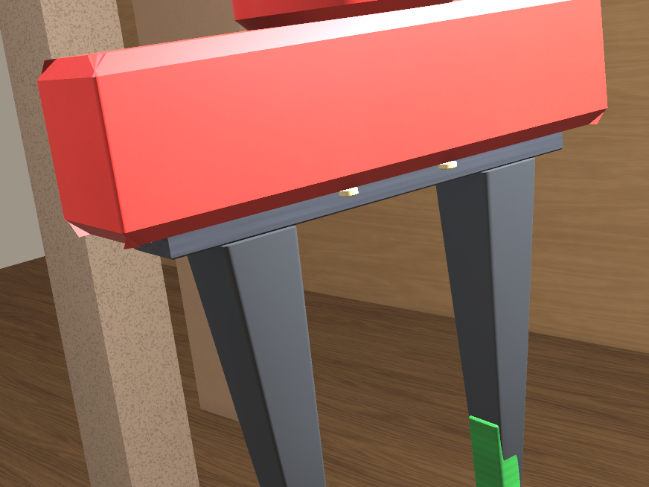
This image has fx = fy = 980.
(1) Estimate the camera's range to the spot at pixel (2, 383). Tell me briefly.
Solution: Estimated at 331.4 cm.
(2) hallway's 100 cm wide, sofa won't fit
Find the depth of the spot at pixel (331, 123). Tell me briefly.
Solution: Depth: 23.4 cm.
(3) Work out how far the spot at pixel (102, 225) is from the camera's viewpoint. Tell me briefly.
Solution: Roughly 21.3 cm.
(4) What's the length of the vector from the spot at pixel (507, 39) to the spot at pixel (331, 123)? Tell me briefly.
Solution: Straight line: 6.3 cm.
